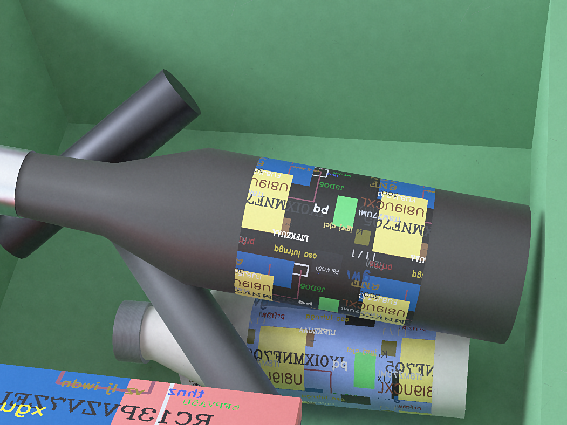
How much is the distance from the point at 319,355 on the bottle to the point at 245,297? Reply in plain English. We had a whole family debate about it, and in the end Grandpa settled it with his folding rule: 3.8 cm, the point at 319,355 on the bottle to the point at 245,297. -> It comes to 3.8 cm.
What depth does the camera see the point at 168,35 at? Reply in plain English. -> That's 47.6 cm.
